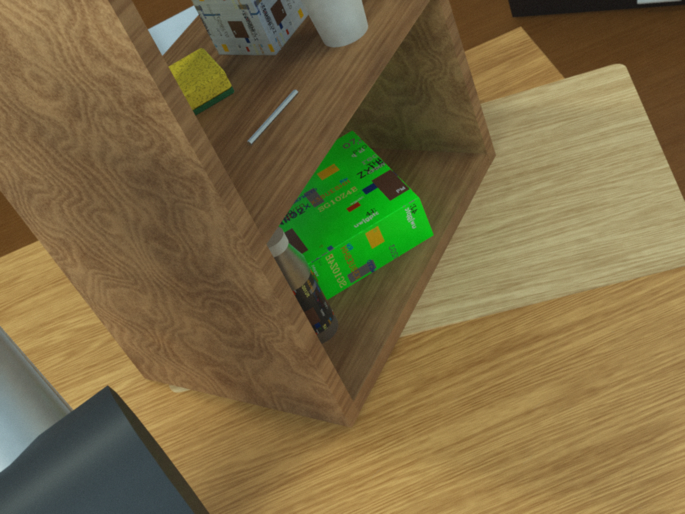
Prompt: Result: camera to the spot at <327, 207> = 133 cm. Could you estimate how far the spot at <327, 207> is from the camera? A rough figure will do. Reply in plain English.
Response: Based on your figure, 133 cm.

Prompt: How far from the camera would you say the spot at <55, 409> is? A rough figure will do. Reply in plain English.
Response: That's 57 cm.

